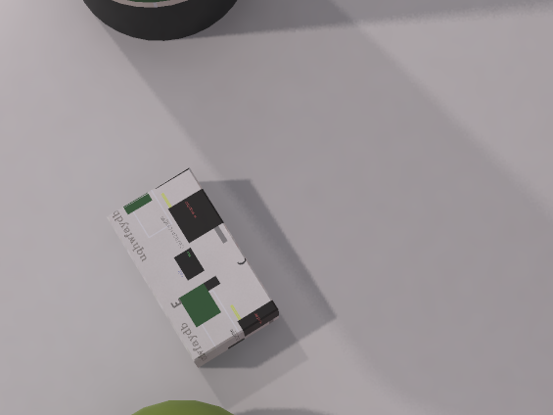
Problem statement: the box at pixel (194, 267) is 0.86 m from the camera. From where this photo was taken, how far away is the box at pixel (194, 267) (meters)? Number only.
0.86
